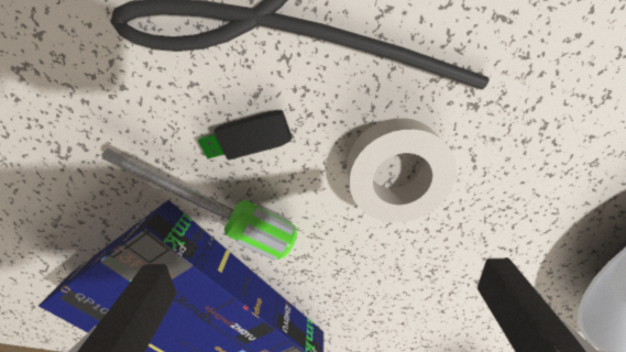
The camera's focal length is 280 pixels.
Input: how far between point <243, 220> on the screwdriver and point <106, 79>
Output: 101 millimetres
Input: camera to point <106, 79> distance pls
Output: Its depth is about 151 millimetres.
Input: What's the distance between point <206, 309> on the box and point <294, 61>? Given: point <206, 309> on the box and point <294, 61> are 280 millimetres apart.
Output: It comes to 280 millimetres.
